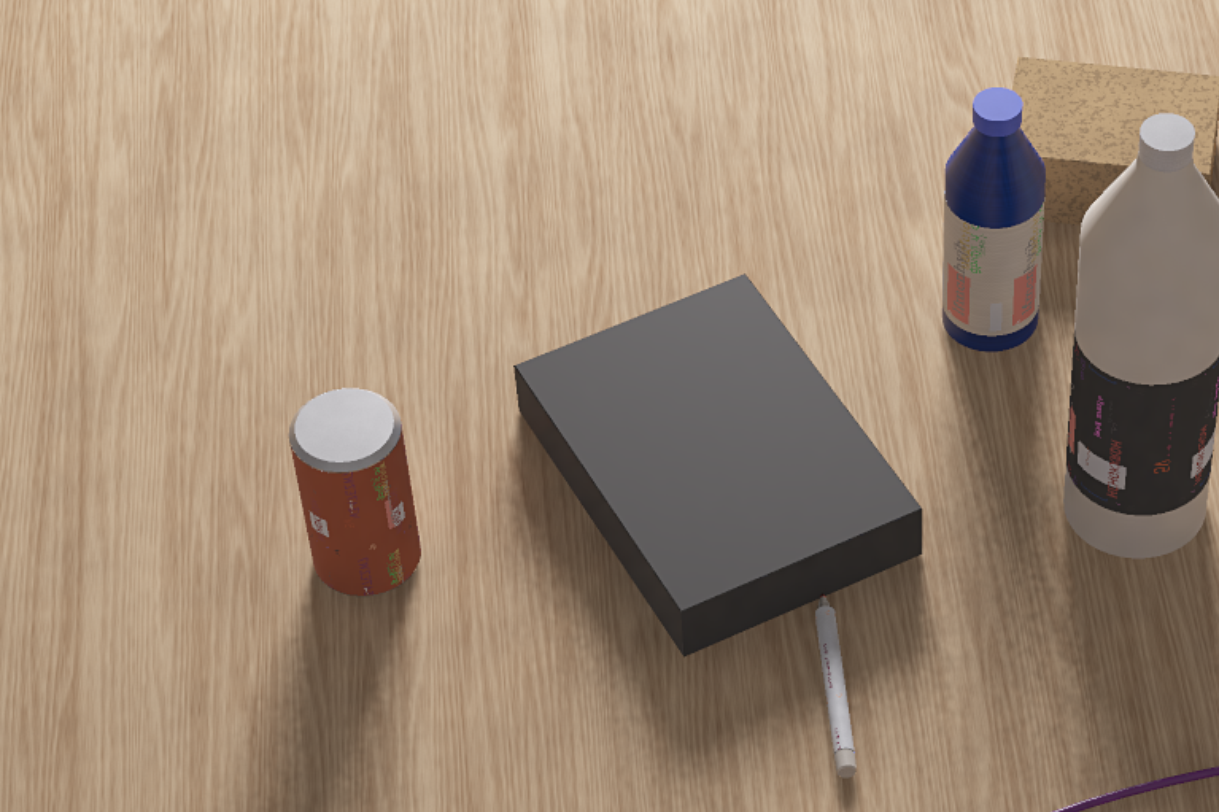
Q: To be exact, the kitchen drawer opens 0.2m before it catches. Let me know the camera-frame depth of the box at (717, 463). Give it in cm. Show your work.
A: True size ≈ 17.1 cm
Edges: (603, 536), (829, 385)
Apparent size = √((829 - 603)² + (536 - 385)²) = 272 px
Focal length ≈ 3490 px
Depth = focal length · true size / apparent size = 3490 · 17.1 / 272 = 219.4 cm
